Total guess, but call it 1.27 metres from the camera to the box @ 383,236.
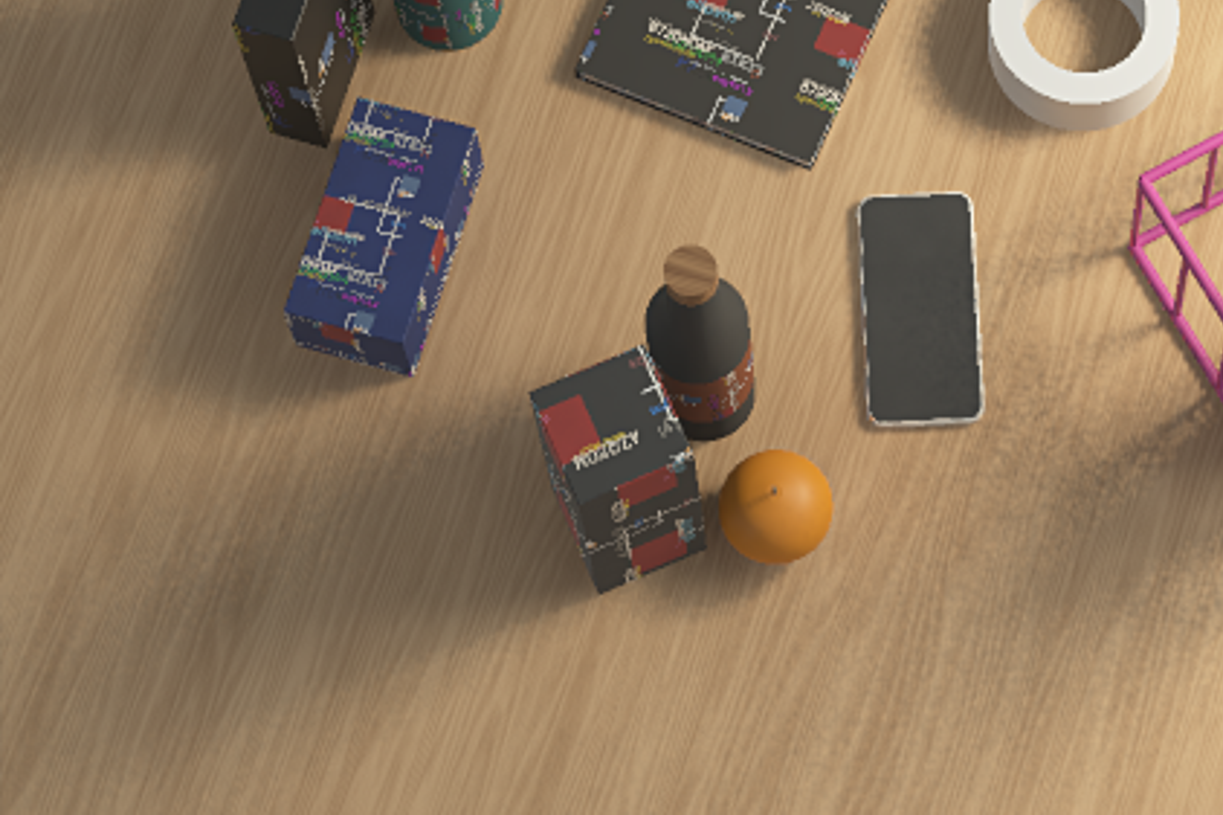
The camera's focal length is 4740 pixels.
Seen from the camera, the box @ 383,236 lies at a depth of 2.81 metres.
